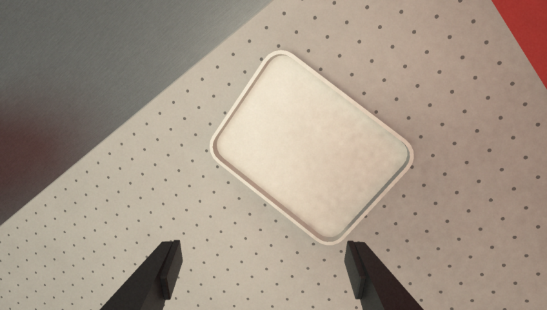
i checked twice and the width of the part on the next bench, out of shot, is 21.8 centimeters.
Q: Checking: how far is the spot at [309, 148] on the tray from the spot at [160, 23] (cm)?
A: 104.8
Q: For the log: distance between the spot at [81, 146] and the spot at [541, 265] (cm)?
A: 146.9
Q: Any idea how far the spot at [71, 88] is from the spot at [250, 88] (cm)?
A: 126.2
